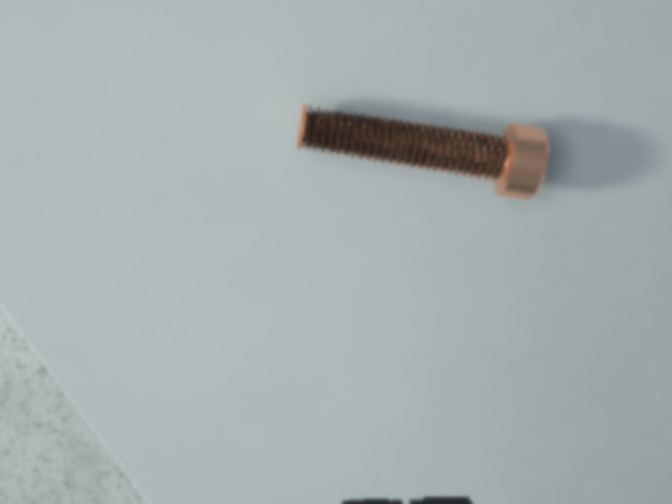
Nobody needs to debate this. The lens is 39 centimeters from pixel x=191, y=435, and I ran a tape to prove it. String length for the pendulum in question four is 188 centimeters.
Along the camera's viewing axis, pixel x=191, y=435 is 39 centimeters out.
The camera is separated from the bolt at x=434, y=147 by 33 centimeters.
